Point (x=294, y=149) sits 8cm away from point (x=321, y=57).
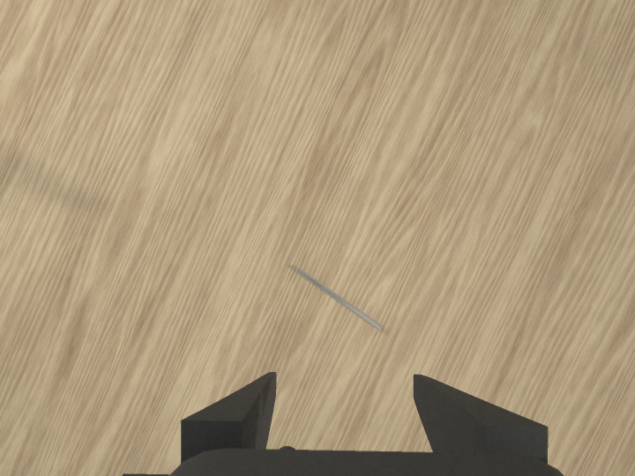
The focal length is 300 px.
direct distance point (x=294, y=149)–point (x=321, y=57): 8cm
